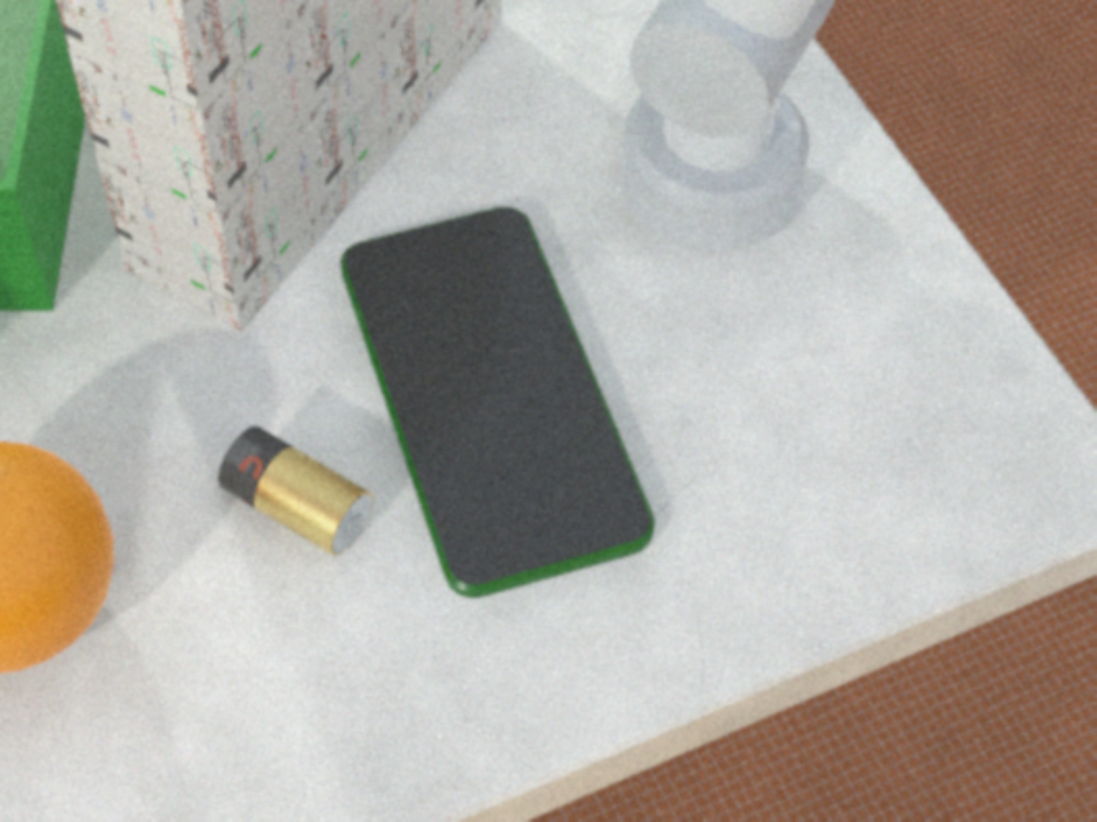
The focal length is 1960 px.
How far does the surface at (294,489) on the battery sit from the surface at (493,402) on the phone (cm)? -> 8.5
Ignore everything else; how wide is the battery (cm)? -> 2.5
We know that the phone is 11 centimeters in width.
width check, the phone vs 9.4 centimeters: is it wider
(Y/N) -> Y
